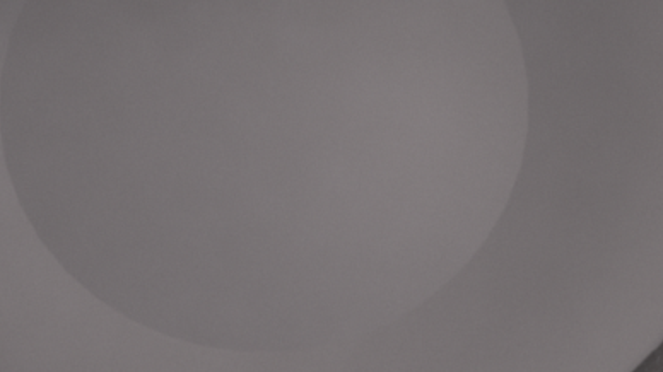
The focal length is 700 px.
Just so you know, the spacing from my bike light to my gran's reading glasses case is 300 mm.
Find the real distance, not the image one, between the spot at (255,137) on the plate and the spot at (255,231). 29 mm.
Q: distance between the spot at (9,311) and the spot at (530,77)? 157 mm.
